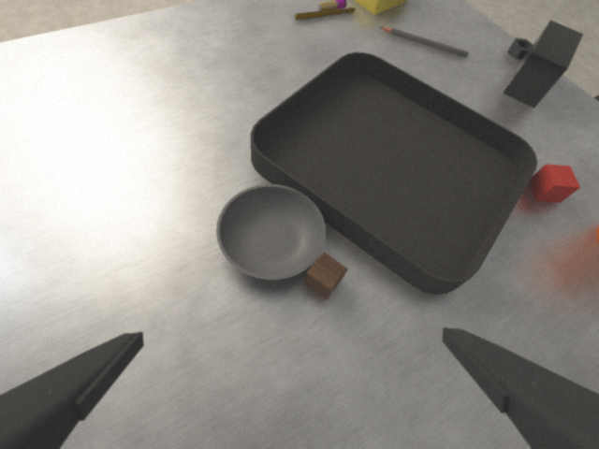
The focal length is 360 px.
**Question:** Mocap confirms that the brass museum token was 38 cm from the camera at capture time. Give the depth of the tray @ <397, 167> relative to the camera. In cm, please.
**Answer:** Roughly 44.7 centimetres.

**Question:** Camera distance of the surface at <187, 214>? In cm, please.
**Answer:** Roughly 38.7 centimetres.

